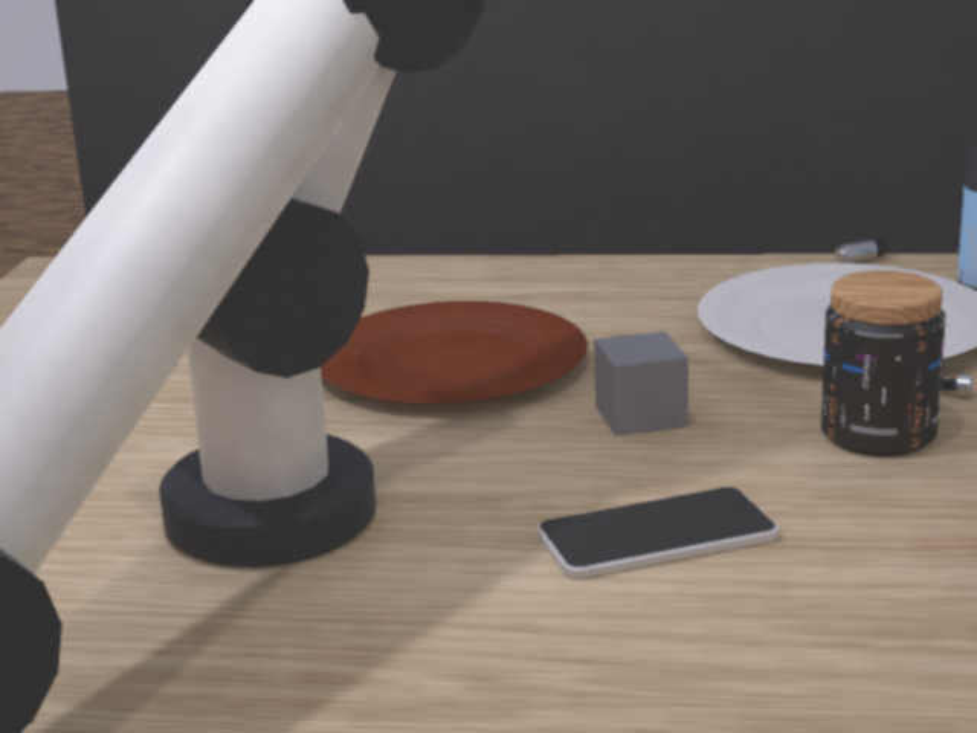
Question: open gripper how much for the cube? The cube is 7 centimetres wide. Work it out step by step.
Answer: Physical span ~ 7.0 cm (your figure)
There's nothing to calculate: the width is 7.0 cm.
